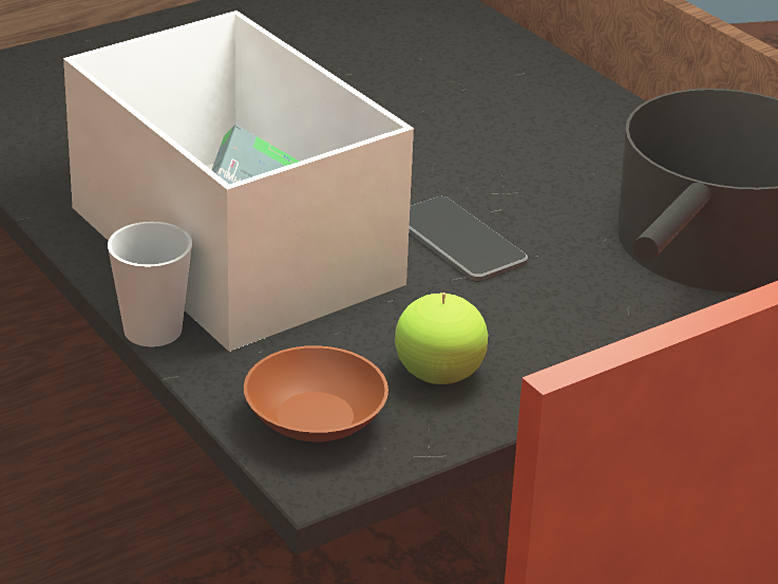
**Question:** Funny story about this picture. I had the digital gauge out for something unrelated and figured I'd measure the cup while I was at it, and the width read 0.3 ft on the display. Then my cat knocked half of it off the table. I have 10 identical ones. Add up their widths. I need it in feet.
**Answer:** 3 ft

